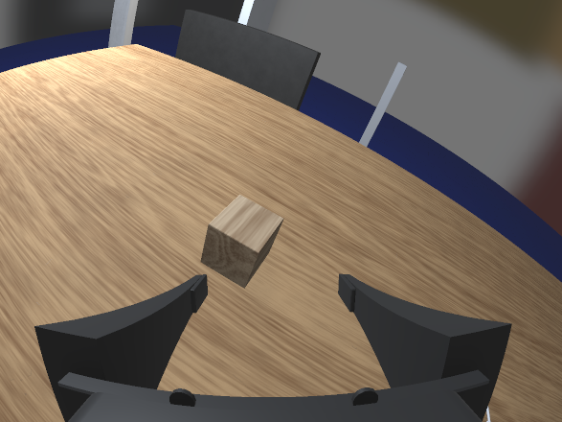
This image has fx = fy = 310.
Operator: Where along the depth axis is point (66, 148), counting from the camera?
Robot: ~14 inches.
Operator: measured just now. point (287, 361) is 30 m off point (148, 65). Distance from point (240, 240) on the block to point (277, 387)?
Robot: ~5 inches.
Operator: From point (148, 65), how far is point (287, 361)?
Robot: About 30 inches, going by the photo. Is 30 m a typo?
